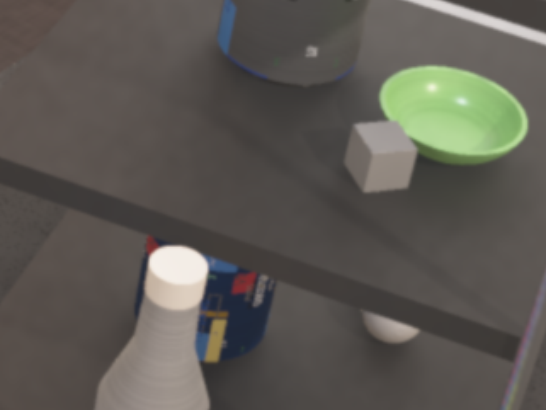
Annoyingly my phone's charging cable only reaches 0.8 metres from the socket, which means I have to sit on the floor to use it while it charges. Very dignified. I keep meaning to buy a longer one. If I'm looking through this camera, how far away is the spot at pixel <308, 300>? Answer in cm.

135.7

